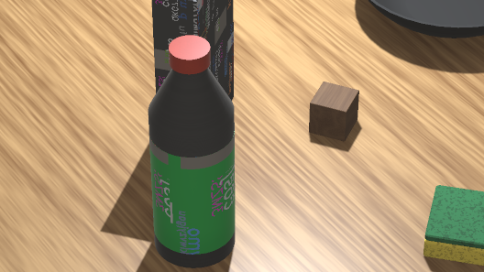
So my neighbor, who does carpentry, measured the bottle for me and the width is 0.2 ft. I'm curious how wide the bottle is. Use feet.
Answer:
0.2 ft
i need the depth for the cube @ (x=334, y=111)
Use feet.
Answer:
4.4 ft
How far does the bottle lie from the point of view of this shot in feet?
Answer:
3.9 ft
